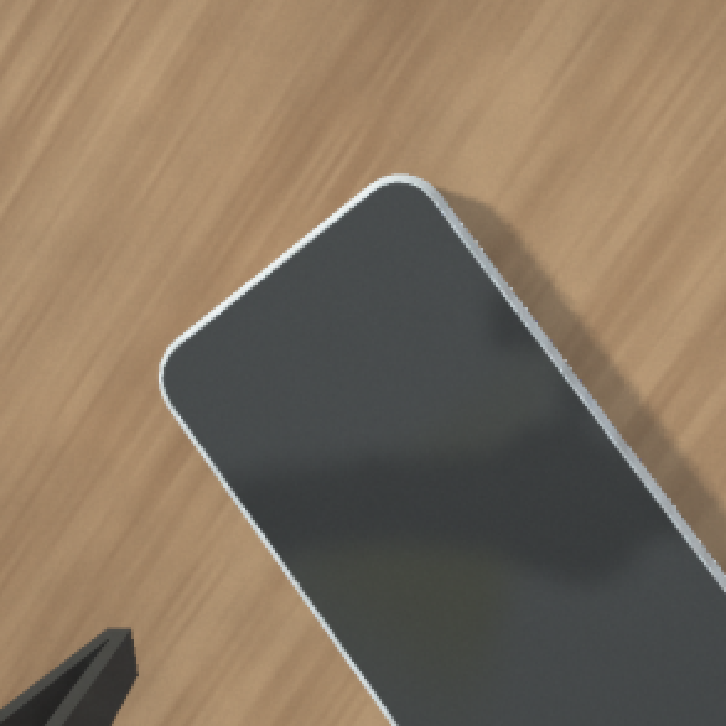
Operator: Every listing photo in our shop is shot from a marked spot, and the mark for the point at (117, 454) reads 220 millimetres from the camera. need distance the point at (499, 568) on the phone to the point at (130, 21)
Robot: 181 millimetres.
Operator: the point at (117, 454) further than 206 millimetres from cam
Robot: Yes.
